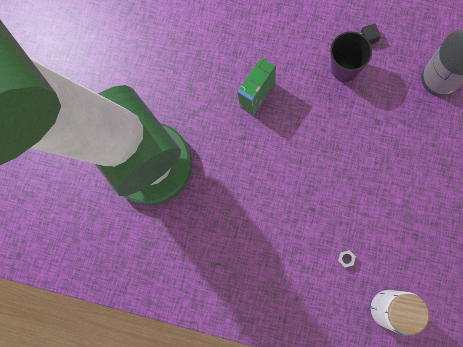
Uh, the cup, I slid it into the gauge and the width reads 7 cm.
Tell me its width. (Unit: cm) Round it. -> 7 cm
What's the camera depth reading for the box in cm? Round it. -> 83 cm
